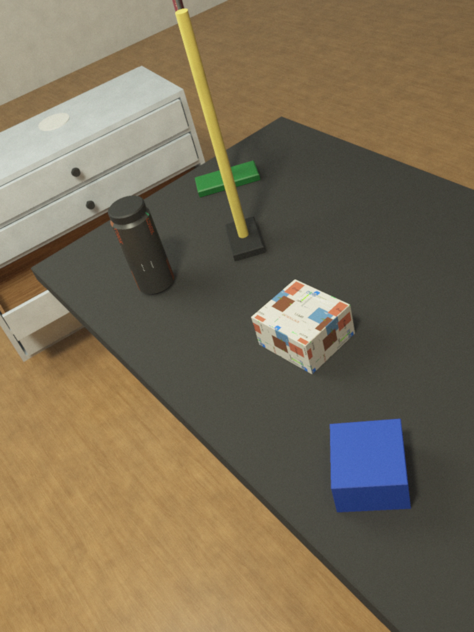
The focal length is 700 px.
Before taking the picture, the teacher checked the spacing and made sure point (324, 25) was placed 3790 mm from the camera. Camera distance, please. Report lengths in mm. 3790
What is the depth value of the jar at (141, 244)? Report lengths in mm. 1039
